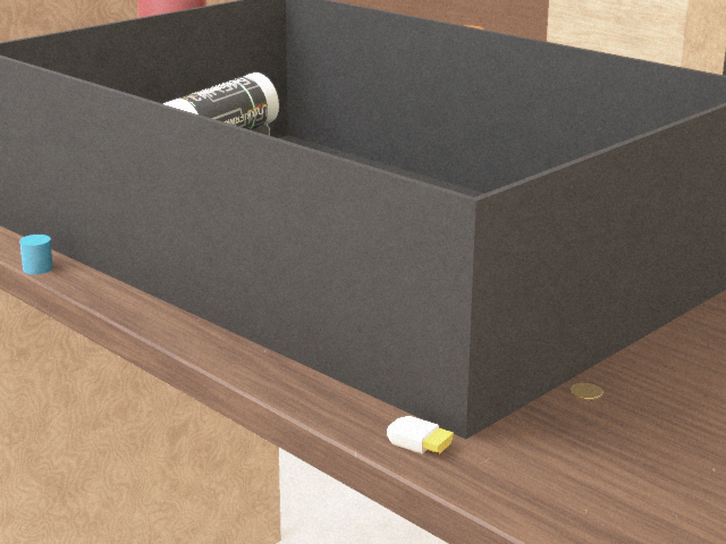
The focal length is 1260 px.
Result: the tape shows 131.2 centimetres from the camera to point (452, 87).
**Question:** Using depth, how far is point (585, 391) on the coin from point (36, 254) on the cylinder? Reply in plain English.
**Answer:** I get 50.2 centimetres.

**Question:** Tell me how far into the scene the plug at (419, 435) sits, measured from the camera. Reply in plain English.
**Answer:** The camera is 84.1 centimetres from the plug at (419, 435).

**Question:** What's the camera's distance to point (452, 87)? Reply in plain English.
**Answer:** It's 131.2 centimetres, as stated.

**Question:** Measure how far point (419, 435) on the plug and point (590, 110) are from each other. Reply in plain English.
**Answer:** It comes to 48 centimetres.

